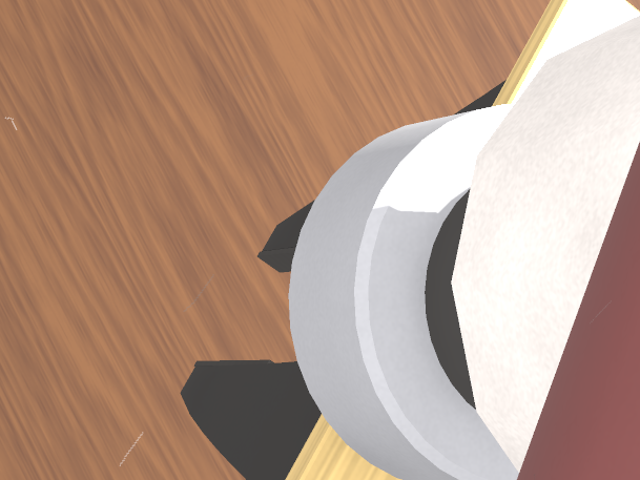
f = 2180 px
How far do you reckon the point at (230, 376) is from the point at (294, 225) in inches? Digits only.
1.4

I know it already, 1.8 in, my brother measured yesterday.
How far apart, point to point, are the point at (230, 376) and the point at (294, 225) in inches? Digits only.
1.8

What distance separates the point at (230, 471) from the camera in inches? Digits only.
25.7

